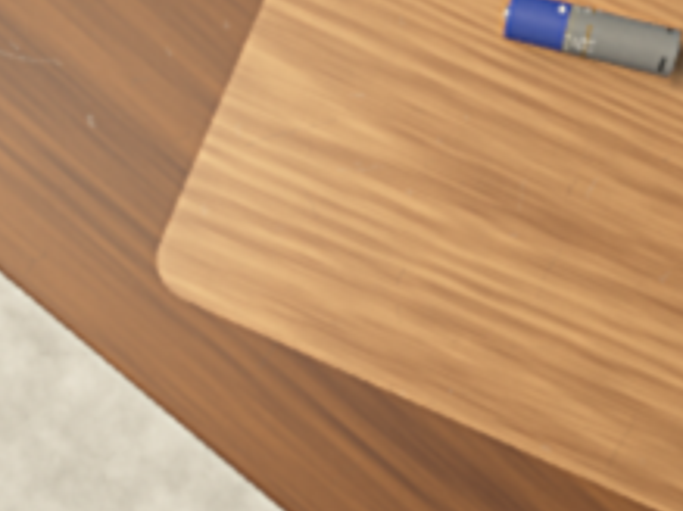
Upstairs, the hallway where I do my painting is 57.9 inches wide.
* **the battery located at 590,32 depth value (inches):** 16.3
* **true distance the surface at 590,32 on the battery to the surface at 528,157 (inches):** 2.1
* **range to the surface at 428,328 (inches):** 17.3
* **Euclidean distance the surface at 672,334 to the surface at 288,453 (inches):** 6.3
